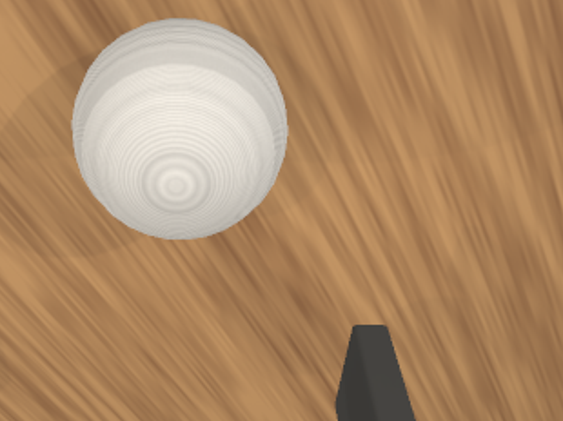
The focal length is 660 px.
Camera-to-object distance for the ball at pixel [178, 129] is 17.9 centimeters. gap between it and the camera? 17.9 centimeters.
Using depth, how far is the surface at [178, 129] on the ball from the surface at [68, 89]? 7.9 centimeters.
